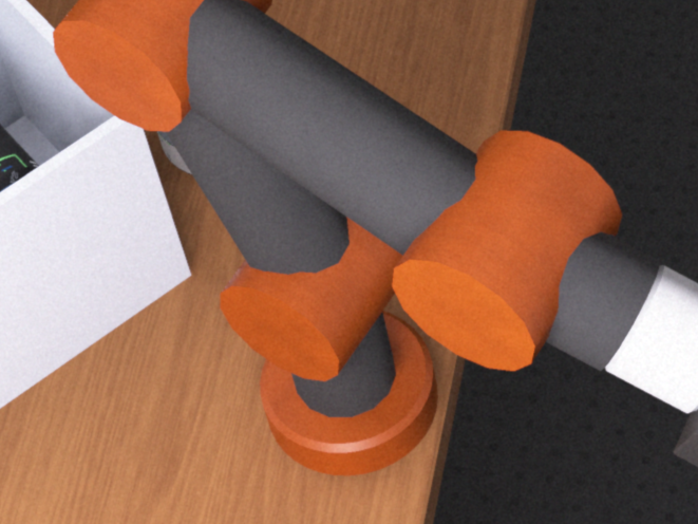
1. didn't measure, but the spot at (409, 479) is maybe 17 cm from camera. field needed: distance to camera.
161 cm.
